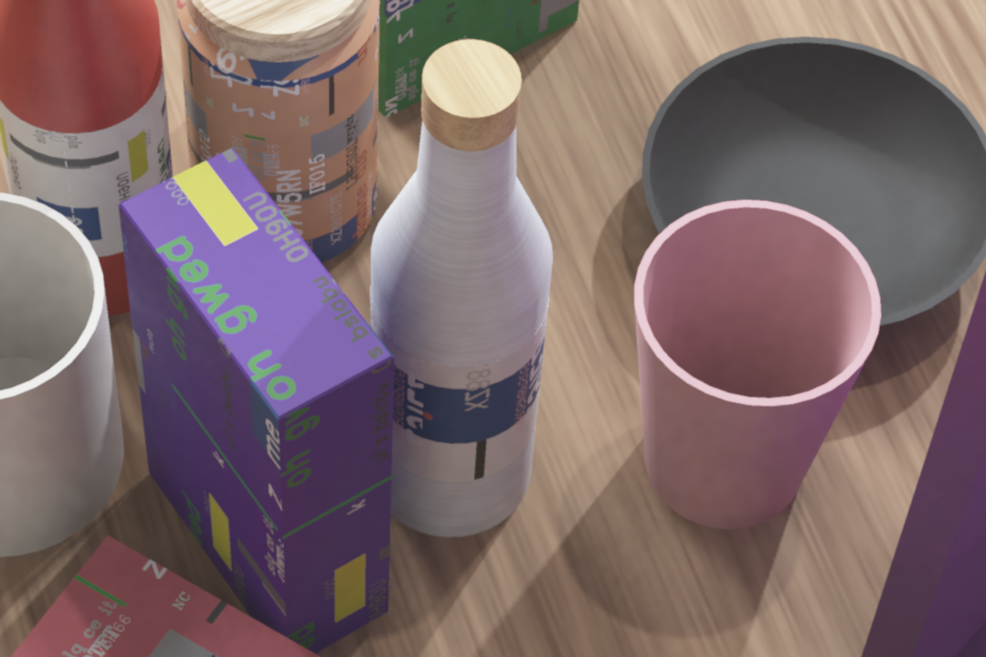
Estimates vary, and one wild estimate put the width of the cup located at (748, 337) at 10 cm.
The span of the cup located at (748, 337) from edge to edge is 8 cm.
